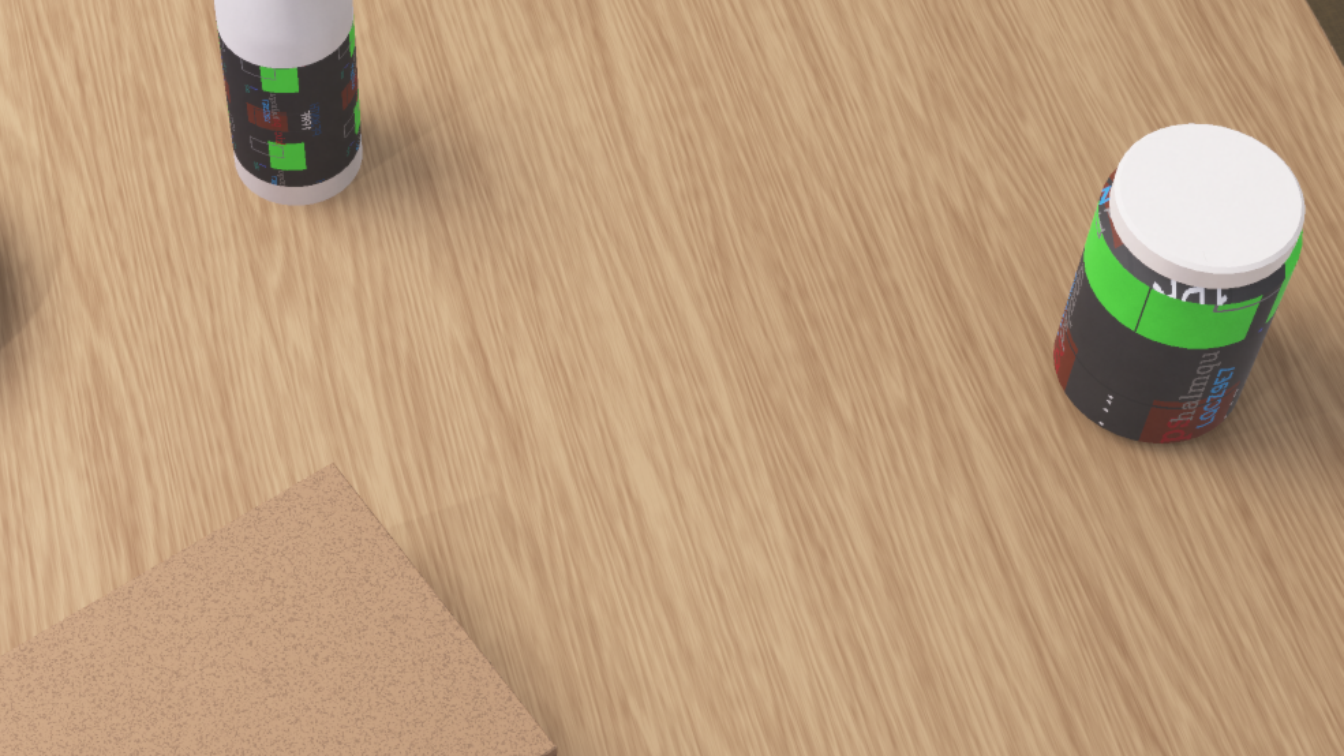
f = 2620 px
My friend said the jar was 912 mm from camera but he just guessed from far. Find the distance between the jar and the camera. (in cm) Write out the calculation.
True span ≈ 8.6 cm
Edge pixels: (1084, 252), (1273, 315)
Apparent span = √((1273 − 1084)² + (315 − 252)²) = 199 px
Depth = focal length × true span / apparent span = 2620 × 8.6 / 199 = 113.2 cm
